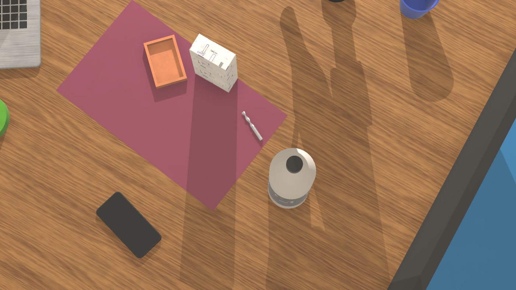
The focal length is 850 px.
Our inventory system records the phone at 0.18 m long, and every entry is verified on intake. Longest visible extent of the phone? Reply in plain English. I'll go with the given 0.18 m.
